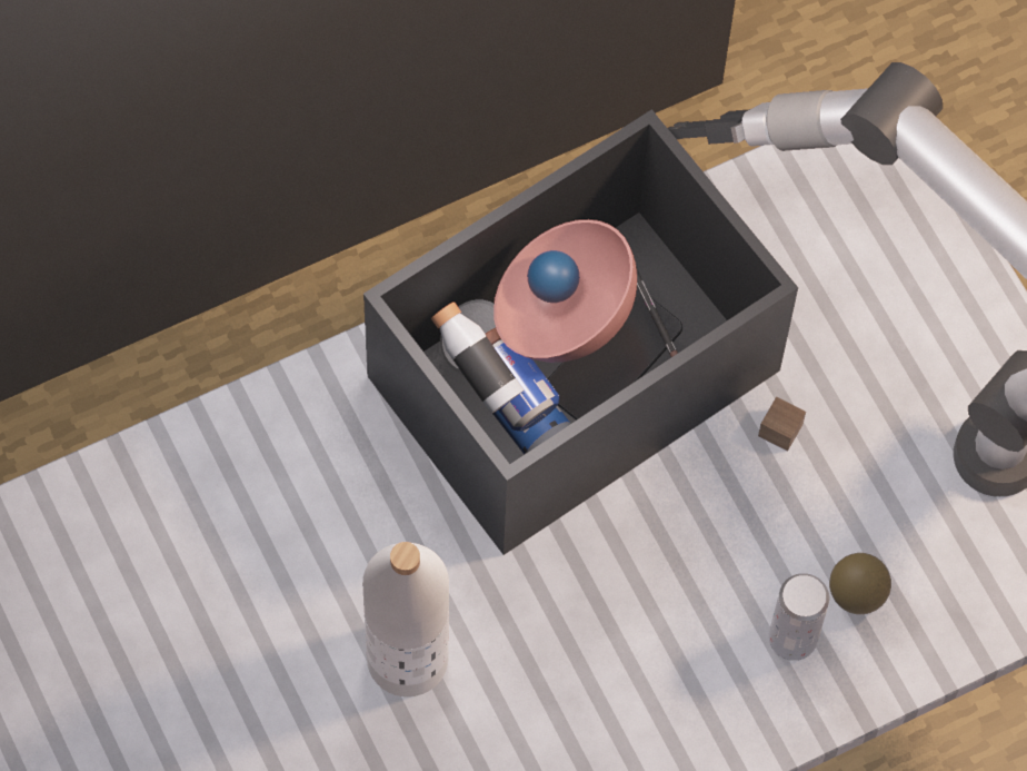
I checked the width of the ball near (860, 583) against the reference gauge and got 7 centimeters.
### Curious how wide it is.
7 centimeters

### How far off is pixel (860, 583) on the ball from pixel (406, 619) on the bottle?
56 centimeters

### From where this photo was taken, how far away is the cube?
420 centimeters

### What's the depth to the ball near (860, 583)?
408 centimeters

